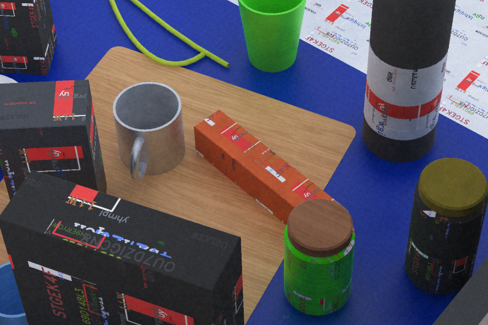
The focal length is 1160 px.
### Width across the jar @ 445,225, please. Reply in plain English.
Close to 2.8 inches.

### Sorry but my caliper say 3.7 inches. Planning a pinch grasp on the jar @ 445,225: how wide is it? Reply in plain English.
It's 3.7 inches.

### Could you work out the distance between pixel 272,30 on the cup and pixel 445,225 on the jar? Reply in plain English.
It comes to 19.4 inches.

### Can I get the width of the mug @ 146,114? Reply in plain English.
3.9 inches

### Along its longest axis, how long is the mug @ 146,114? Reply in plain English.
5.6 inches end to end.

